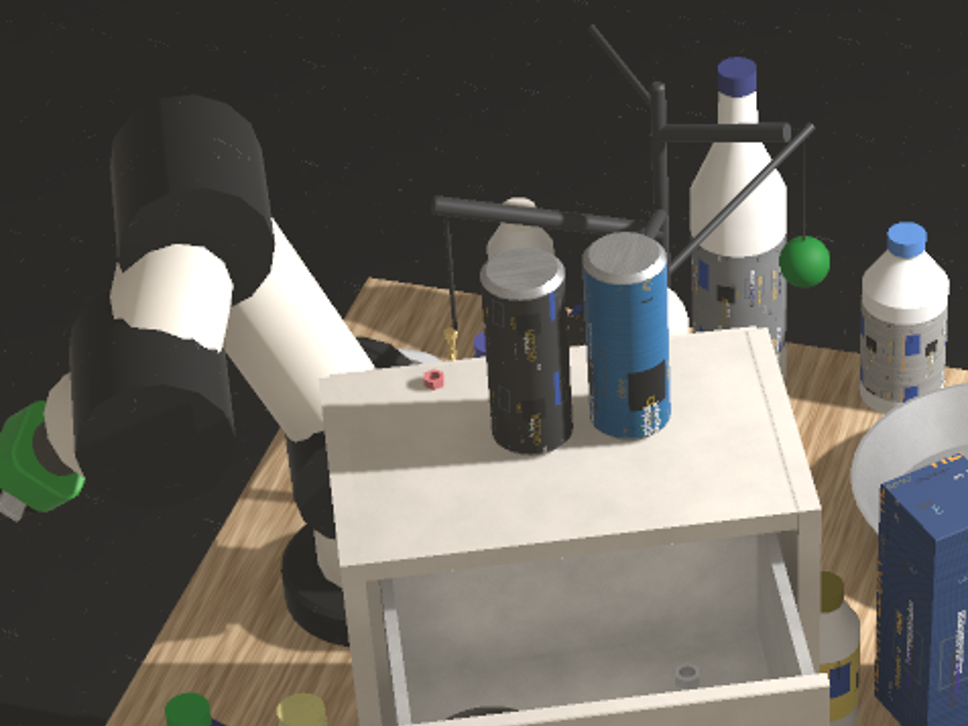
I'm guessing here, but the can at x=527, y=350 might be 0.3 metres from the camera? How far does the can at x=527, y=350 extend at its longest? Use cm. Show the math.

Distance from the camera ≈ 198.6 cm
Opposite edges: (520, 248), (533, 455)
Span in the image = √((533 − 520)² + (455 − 248)²) = 207 px
Focal length ≈ 3130 px
Physical span = distance from the camera × span in the image ÷ focal length = 198.6 × 207 ÷ 3130 = 13.1 cm
